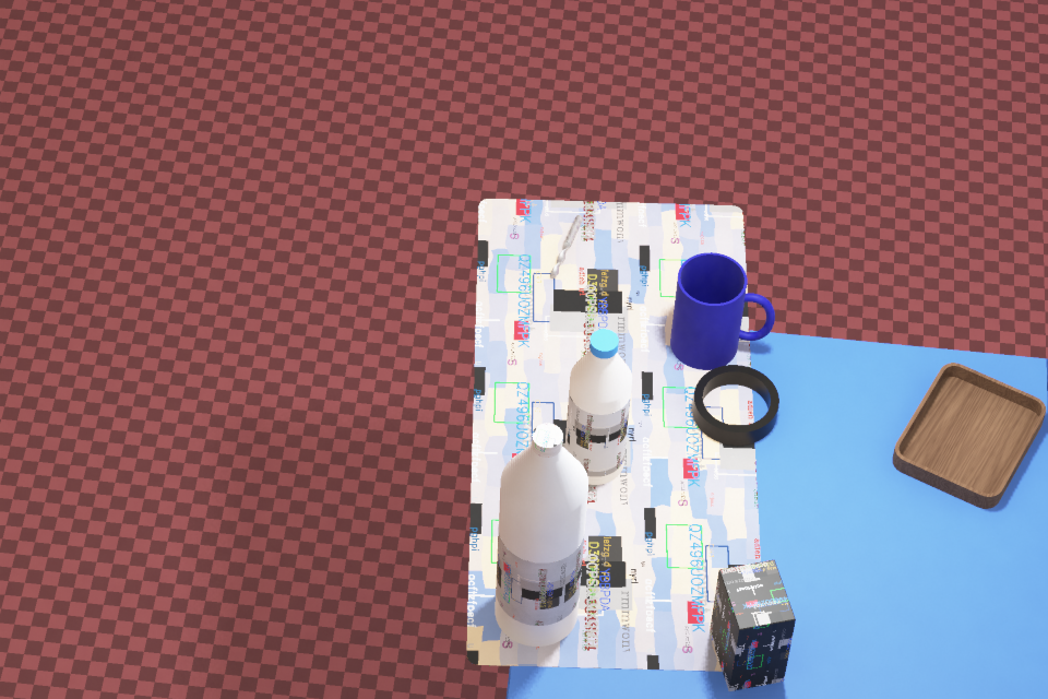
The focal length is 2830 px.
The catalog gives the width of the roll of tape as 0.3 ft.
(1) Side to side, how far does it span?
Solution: 0.3 ft wide.
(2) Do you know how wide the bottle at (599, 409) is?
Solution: 0.2 ft
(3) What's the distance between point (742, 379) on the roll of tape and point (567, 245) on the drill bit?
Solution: Straight line: 0.9 ft.
